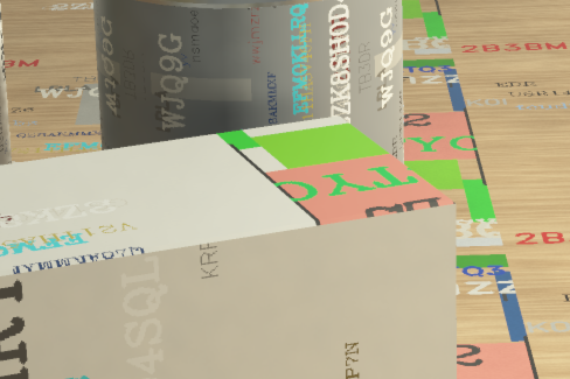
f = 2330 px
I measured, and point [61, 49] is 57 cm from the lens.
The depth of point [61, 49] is 57 cm.
